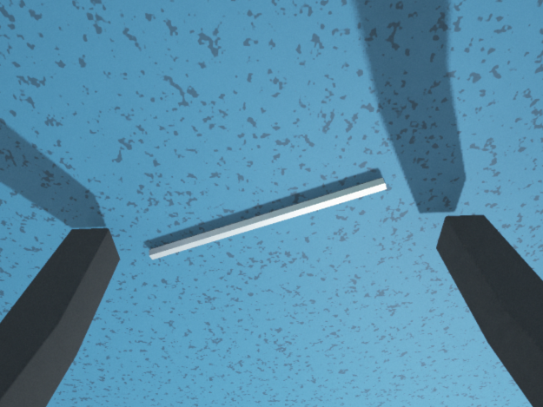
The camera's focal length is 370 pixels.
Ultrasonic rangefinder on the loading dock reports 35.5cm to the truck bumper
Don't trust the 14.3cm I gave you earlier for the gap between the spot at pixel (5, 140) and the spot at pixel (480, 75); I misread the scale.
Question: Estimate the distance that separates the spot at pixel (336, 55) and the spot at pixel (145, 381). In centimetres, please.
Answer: About 14.2cm.

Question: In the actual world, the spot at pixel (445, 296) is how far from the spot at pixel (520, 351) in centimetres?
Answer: About 5.7cm.

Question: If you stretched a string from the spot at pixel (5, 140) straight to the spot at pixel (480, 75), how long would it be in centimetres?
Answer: About 10.8cm.

